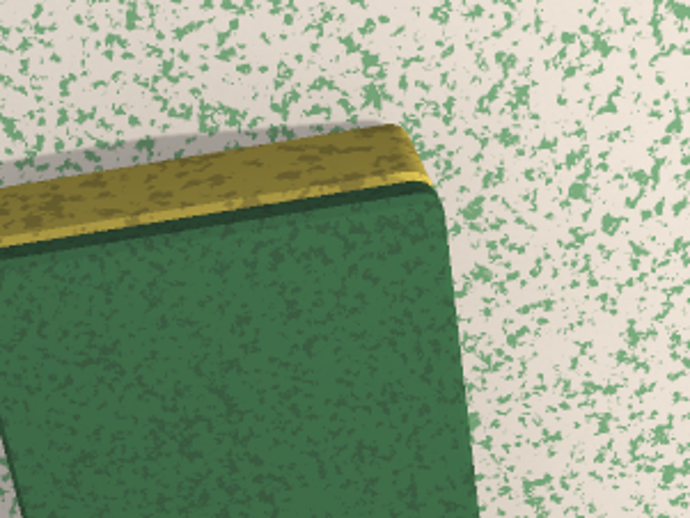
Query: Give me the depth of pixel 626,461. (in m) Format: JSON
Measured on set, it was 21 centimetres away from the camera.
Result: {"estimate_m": 0.21}
